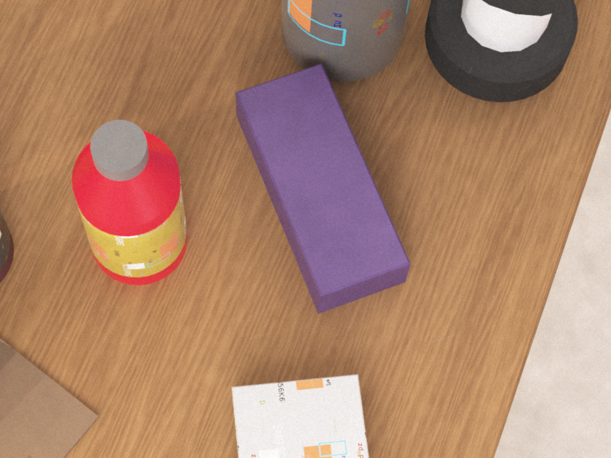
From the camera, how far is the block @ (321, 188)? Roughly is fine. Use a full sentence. The distance from the camera to the block @ (321, 188) is 0.87 metres.
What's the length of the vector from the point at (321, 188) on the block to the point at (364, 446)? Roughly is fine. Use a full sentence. Measured point to point, the point at (321, 188) on the block and the point at (364, 446) are 0.16 metres apart.
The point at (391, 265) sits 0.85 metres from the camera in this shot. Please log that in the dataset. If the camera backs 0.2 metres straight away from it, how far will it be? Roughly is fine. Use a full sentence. Going by the figure you gave, it's 1.05 metres.
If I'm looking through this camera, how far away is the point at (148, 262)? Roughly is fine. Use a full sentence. The scene depth at the point at (148, 262) is 0.84 metres.
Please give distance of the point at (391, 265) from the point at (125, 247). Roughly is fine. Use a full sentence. Measured in 3D, the distance from the point at (391, 265) to the point at (125, 247) is 0.16 metres.
